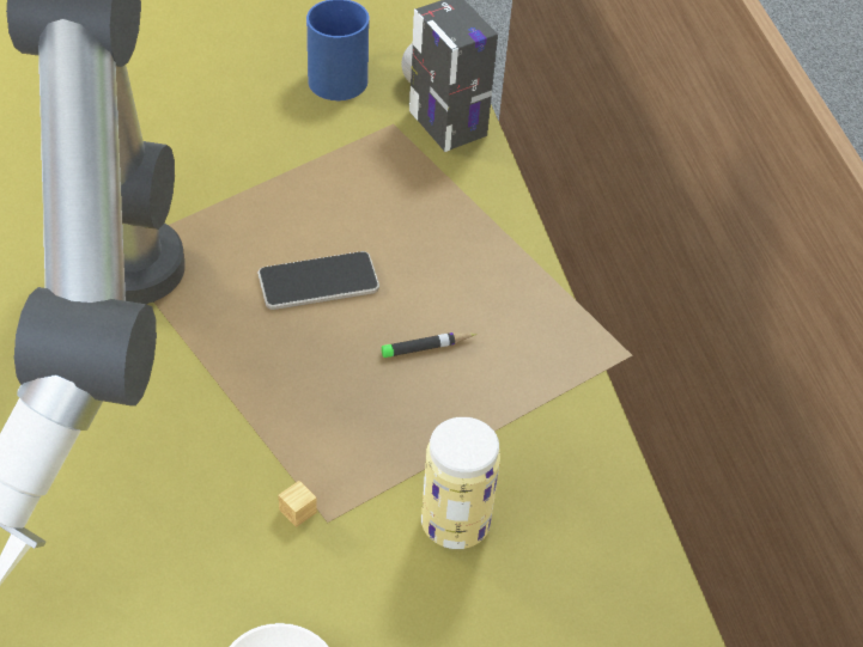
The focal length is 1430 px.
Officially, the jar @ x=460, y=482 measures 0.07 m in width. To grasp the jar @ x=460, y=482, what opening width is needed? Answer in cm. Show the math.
Actual span = 7.0 cm (as stated)
No estimate is needed, so the answer is 7.0 cm.
